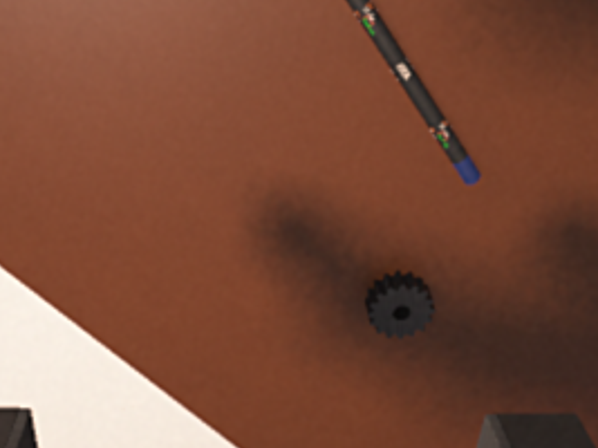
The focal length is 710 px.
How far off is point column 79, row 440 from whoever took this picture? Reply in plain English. Roughly 0.362 meters from the viewpoint.
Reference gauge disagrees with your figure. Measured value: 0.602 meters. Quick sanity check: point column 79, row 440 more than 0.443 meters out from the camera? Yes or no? yes
